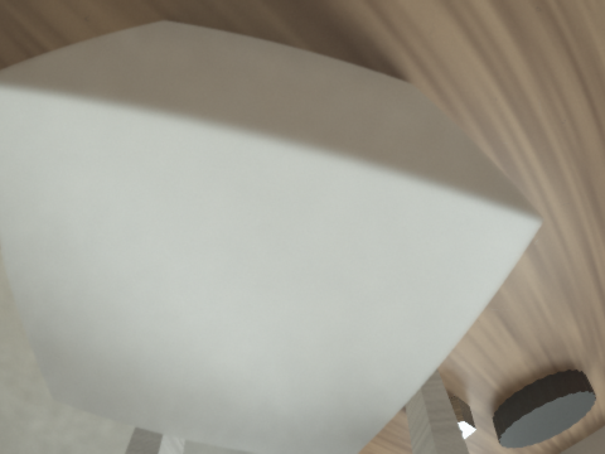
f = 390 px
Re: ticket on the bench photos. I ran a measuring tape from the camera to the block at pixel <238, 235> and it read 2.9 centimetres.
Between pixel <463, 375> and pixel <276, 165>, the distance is 12.3 centimetres.
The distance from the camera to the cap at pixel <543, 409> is 11.8 centimetres.
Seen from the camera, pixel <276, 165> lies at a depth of 2.6 centimetres.
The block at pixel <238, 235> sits 2.9 centimetres from the camera.
